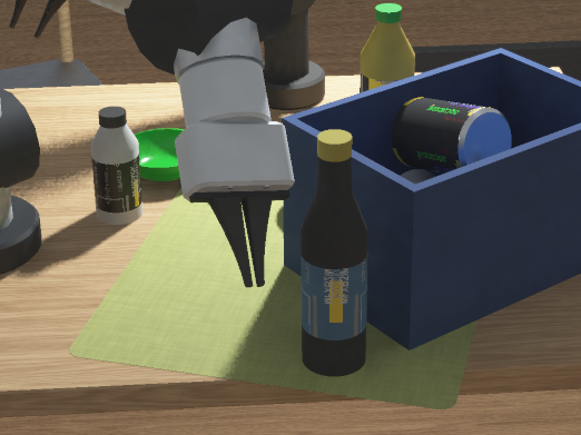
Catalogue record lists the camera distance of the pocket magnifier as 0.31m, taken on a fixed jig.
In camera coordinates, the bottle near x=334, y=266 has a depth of 1.3m.
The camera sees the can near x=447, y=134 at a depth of 1.4m.
